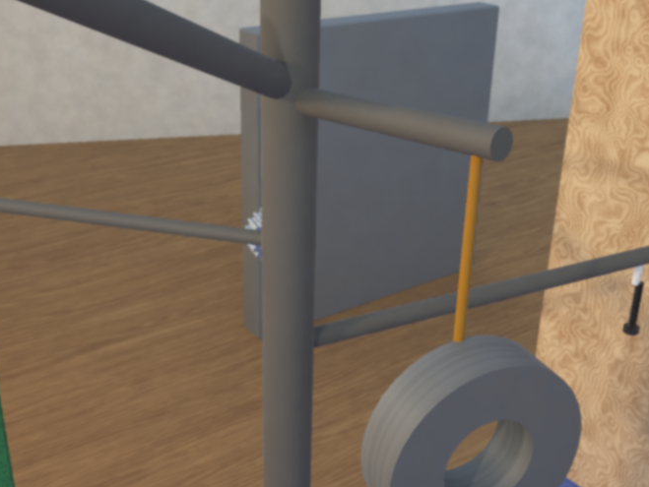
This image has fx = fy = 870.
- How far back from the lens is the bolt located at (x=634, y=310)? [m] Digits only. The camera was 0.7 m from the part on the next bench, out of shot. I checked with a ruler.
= 0.41
